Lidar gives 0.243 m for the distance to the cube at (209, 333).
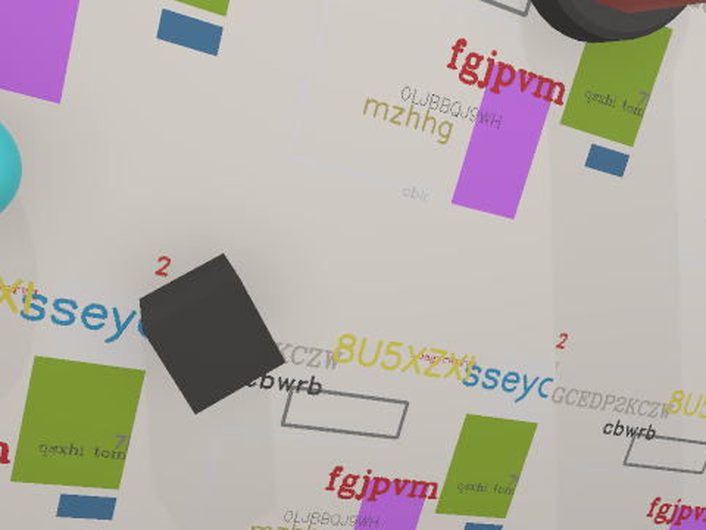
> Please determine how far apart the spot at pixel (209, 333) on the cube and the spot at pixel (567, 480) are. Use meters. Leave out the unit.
0.237
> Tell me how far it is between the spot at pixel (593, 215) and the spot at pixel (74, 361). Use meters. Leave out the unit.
0.254
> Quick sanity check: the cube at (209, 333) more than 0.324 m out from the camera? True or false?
false
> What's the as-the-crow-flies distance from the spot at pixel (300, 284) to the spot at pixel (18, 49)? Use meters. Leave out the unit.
0.145
